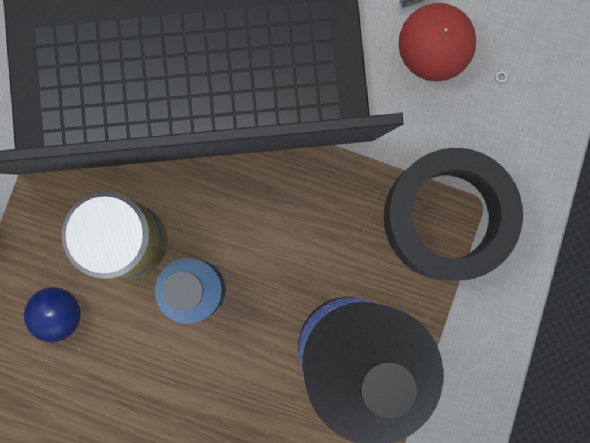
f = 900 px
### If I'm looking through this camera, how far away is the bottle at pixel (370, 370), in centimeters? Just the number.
49

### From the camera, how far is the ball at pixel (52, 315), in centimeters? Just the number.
75

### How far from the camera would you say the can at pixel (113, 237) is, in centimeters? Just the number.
68

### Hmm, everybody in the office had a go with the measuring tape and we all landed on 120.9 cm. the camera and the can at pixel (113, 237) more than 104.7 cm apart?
yes

